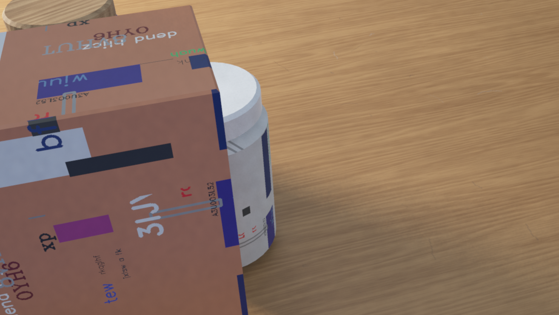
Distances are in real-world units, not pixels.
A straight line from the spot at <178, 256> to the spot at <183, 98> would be 2.3 inches long.
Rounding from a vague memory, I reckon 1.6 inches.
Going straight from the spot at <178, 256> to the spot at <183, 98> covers 2.3 inches.
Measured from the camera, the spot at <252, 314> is 13.4 inches away.
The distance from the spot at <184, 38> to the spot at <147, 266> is 2.9 inches.
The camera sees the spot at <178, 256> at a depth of 7.8 inches.
